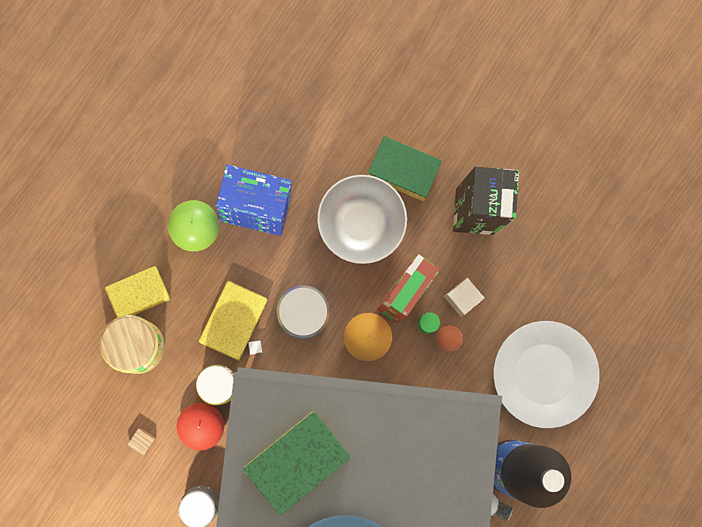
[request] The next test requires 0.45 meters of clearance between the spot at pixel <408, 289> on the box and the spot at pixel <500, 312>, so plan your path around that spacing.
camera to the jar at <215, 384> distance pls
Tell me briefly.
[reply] The depth is 1.83 meters.
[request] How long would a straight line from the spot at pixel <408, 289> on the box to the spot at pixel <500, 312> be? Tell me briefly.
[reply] Approximately 0.24 meters.
